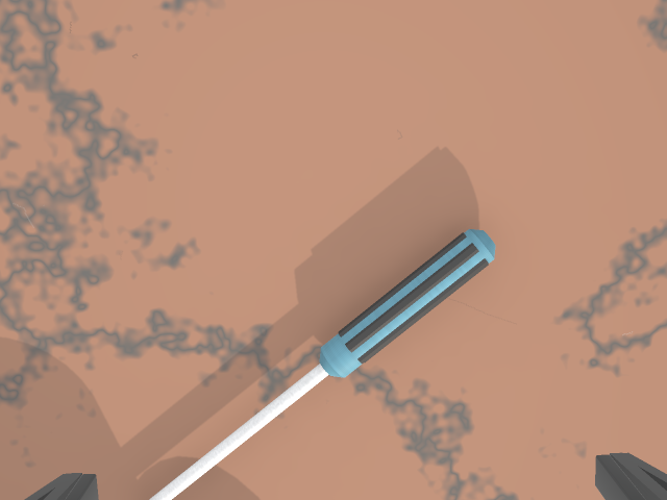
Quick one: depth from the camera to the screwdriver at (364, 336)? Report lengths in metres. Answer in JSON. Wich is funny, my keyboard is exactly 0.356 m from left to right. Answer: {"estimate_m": 0.218}
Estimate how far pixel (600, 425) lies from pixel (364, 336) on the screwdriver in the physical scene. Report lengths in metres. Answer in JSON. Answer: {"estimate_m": 0.087}
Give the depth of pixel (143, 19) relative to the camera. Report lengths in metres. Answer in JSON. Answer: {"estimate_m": 0.208}
